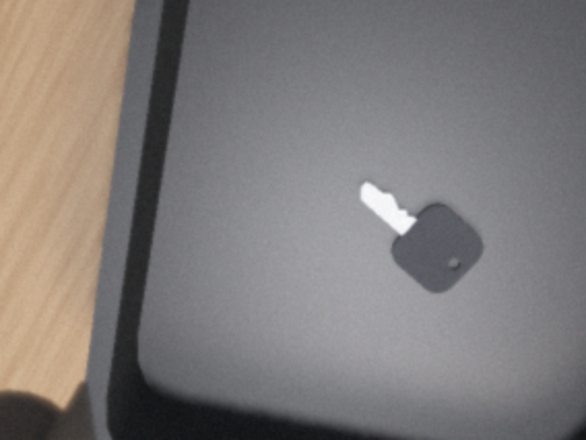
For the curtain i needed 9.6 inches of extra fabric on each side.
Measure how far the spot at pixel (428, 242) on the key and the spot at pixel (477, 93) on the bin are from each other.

Approximately 2 inches.

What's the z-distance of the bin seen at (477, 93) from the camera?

Approximately 11.1 inches.

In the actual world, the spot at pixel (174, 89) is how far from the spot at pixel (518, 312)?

Approximately 5.6 inches.

